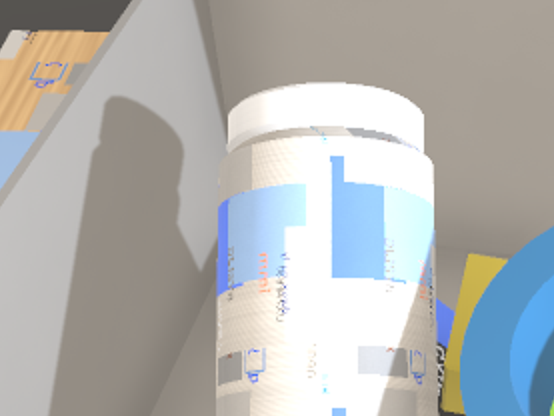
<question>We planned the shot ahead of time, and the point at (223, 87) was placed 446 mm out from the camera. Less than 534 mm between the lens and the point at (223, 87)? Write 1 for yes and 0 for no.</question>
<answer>1</answer>
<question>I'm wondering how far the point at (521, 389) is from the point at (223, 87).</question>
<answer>196 mm</answer>
